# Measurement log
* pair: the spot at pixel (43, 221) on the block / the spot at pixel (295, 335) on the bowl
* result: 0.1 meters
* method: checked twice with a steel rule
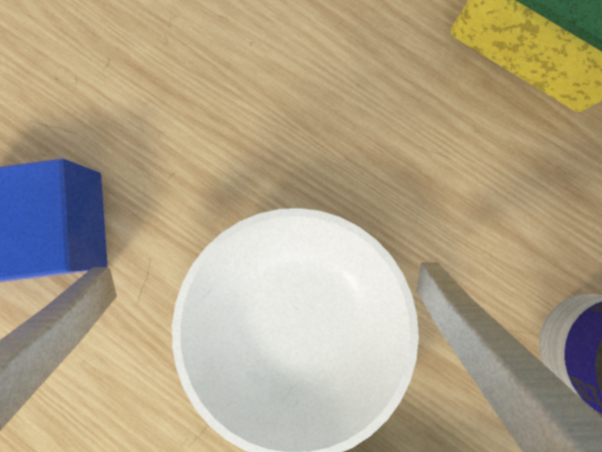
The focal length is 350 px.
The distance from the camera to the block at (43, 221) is 0.124 meters.
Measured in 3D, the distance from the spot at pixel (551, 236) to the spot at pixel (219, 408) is 0.144 meters.
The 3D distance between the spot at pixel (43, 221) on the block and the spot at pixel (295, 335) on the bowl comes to 0.1 meters.
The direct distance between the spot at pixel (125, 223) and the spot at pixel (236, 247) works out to 0.054 meters.
